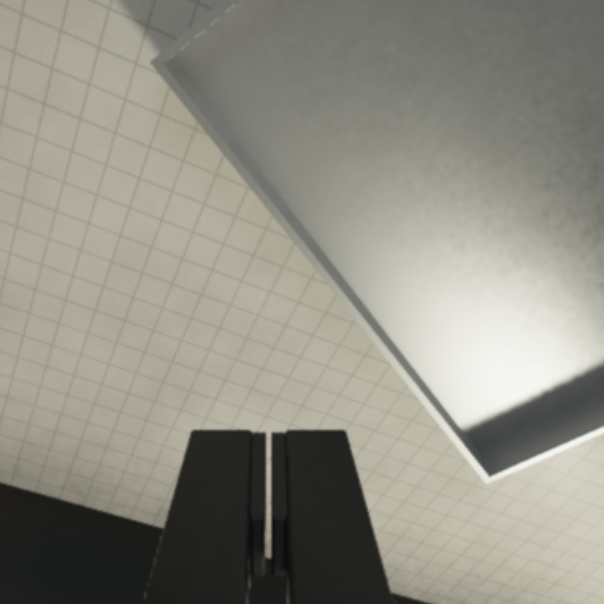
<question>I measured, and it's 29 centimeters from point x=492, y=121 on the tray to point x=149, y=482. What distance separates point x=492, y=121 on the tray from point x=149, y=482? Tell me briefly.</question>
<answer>The answer is 29 centimeters.</answer>
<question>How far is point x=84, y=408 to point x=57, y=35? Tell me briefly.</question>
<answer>I get 20.4 centimeters.</answer>
